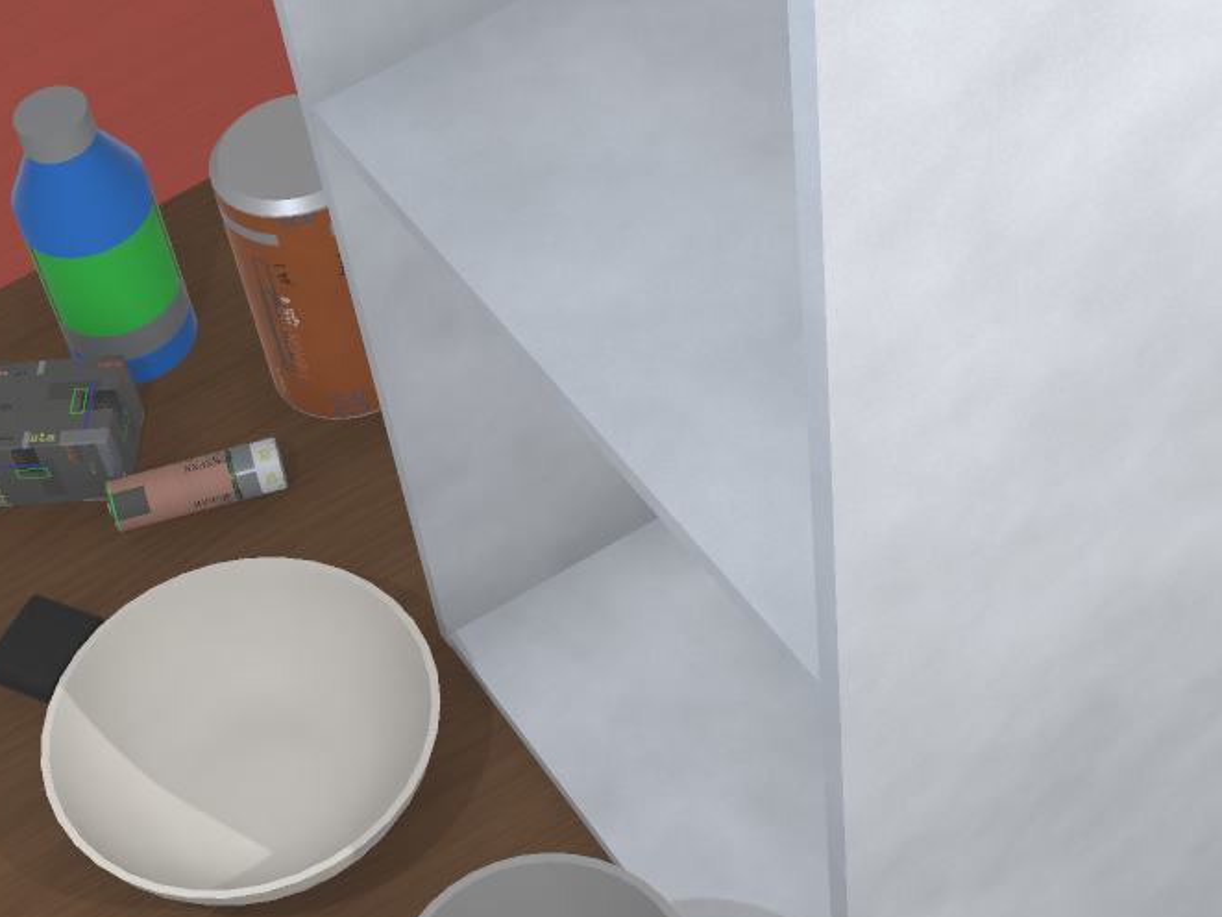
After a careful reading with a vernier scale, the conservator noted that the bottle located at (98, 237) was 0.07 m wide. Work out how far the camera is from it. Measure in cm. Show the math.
Real span ≈ 7.0 cm (given)
Endpoints: (31, 257), (159, 212)
Apparent span = √((159 − 31)² + (257 − 212)²) = 136 px
Focal length ≈ 2330 px
Distance = focal length × real span ÷ apparent span = 2330 × 7.0 ÷ 136 = 119.9 cm
